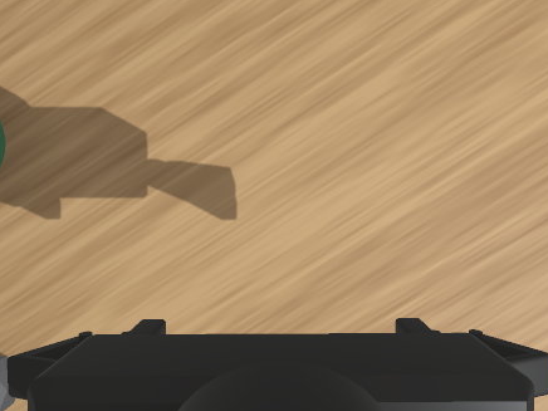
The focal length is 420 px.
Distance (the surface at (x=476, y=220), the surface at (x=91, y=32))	0.263 m
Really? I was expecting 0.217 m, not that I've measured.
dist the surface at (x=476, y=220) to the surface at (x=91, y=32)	0.263 m
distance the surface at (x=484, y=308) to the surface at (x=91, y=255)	0.25 m
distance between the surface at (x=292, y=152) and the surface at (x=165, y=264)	0.106 m
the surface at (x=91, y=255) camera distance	0.267 m
